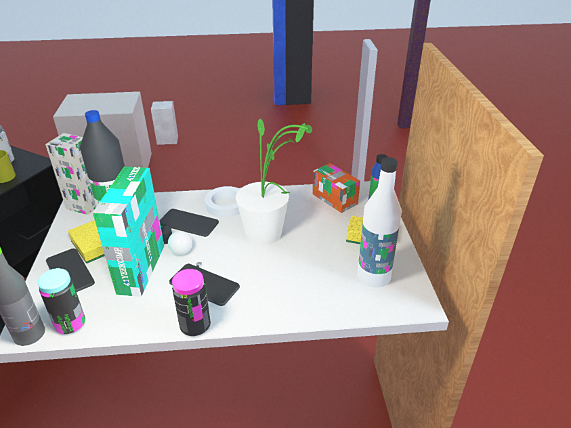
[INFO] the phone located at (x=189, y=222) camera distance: 1.293m
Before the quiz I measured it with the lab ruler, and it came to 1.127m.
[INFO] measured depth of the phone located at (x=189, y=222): 1.127m
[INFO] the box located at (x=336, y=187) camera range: 1.142m
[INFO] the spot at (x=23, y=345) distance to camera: 0.862m
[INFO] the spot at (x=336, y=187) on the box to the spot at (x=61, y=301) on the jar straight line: 0.61m
